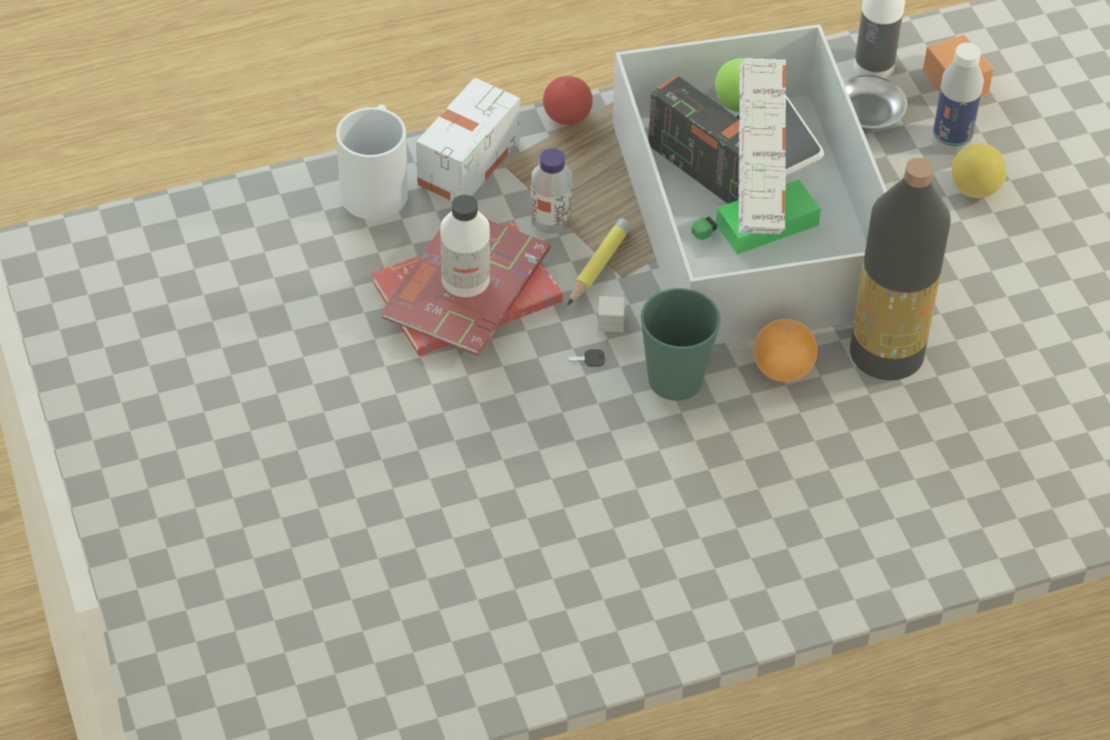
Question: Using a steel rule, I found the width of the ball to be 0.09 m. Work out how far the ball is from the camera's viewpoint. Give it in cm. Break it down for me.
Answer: Physical size ≈ 9.0 cm, as given
Edges: (959, 190), (998, 150)
Size in the image = sqrt((998 - 959)^2 + (190 - 150)^2) = 56 px
Focal length ≈ 2670 px
Distance = focal length * physical size / size in the image = 2670 * 9.0 / 56 = 429.1 cm
